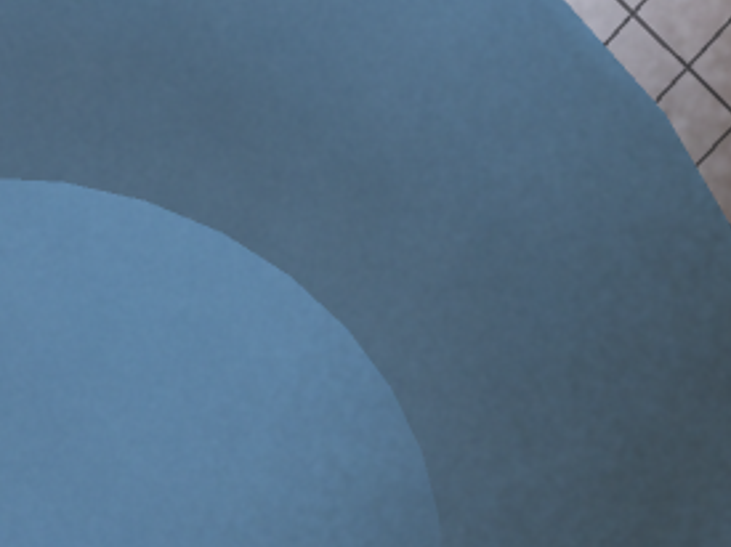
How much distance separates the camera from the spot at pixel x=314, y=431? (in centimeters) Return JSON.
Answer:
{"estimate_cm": 19}
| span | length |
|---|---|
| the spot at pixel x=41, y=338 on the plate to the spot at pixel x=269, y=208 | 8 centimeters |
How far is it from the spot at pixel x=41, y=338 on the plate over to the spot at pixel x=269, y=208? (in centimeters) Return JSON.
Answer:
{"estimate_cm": 8}
